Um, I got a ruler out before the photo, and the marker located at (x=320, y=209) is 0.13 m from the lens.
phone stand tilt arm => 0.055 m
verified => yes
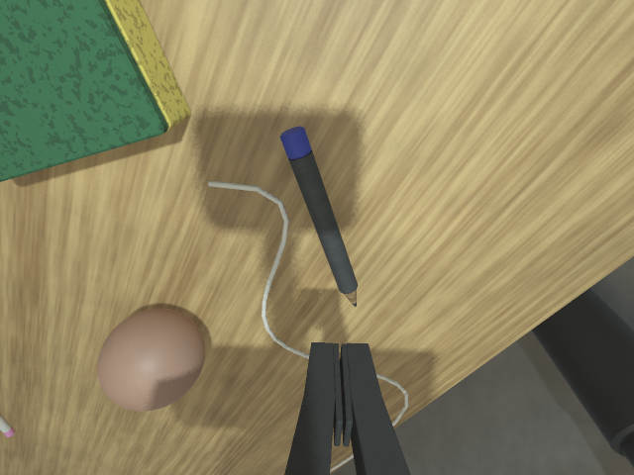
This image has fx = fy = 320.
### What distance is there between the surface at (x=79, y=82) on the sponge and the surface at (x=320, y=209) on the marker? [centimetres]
Approximately 8.6 cm

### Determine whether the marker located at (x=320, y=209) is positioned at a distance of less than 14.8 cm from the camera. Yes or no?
Yes

